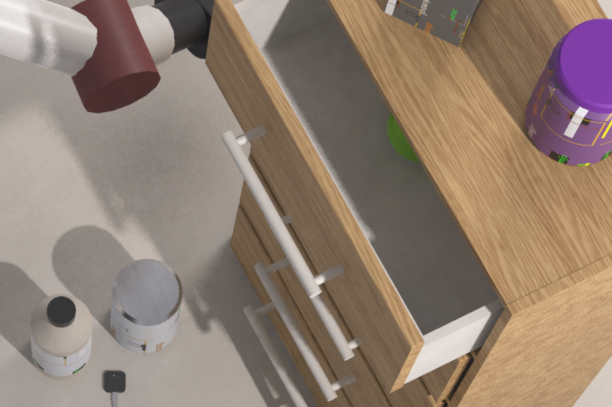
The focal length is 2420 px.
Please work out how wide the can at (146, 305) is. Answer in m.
0.07m, roughly.

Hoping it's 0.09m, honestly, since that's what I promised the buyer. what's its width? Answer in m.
Approximately 0.07m.

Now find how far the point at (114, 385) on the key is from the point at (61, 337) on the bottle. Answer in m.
Roughly 0.13m.

